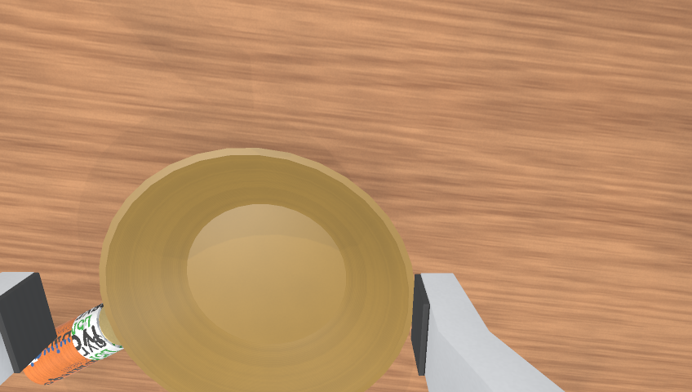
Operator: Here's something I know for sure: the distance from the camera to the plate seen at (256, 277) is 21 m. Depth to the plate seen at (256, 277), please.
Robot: I think there's been a mix-up: it looks like 21 centimeters, not 21 m.
